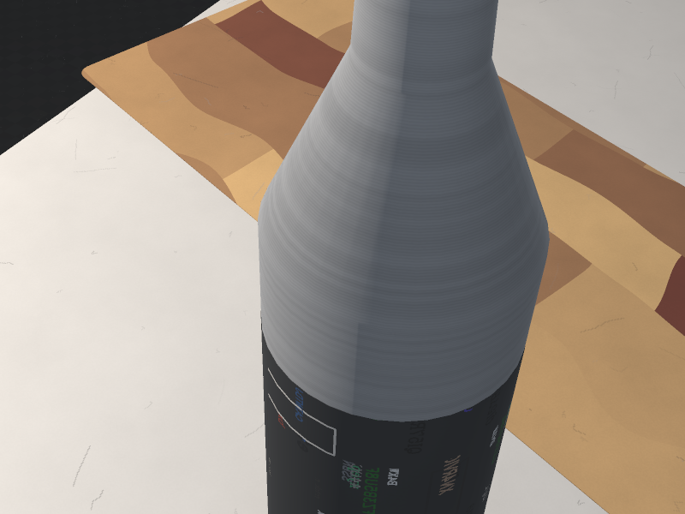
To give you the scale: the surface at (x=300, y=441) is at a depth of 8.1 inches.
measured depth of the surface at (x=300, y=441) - 8.1 inches
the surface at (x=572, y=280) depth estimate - 14.5 inches
